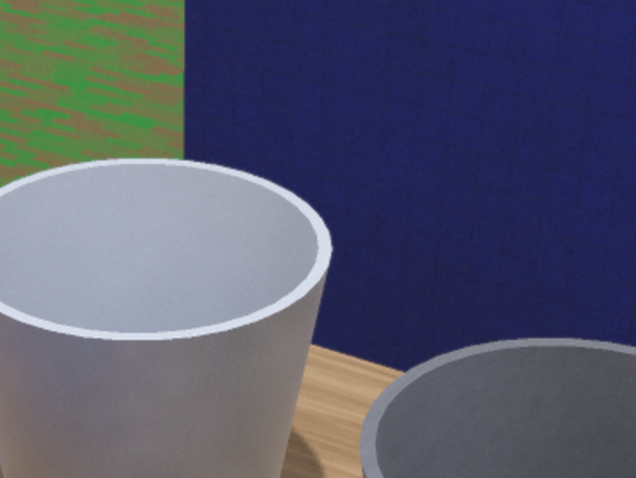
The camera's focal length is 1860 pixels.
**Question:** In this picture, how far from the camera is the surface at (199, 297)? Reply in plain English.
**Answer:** About 47.5 cm.

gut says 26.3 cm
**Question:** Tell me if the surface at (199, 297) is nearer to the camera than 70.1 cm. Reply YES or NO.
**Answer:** YES

